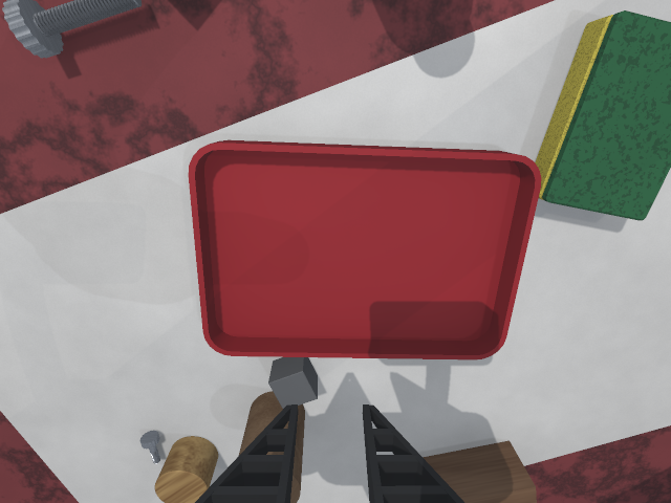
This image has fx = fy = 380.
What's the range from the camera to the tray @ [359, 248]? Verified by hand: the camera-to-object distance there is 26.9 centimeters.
26.9 centimeters.
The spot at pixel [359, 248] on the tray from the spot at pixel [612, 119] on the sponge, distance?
16.9 centimeters.
